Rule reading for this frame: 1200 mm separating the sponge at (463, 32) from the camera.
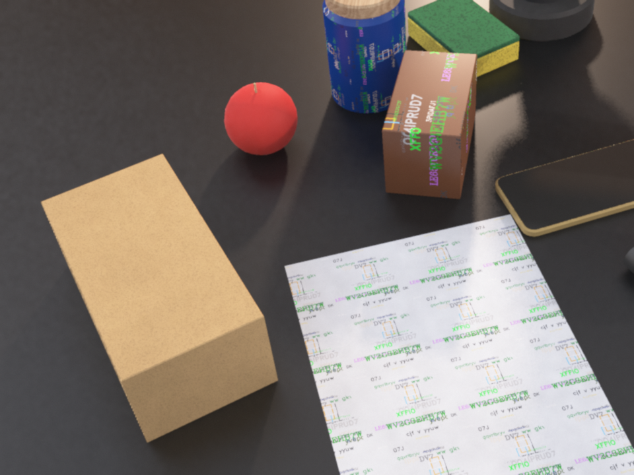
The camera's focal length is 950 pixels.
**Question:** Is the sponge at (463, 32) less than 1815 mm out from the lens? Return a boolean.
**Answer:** true

